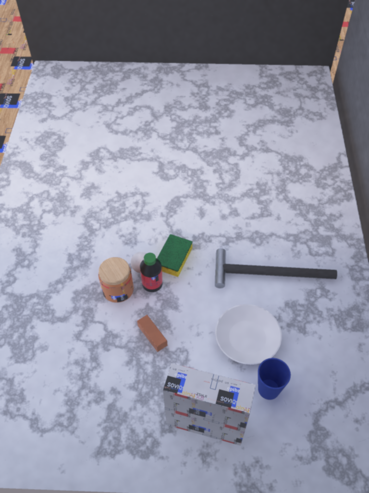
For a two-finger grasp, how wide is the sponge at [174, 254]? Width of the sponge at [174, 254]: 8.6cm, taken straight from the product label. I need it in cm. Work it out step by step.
Actual span = 8.6 cm (your figure)
There's nothing to calculate: the width is 8.6 cm.
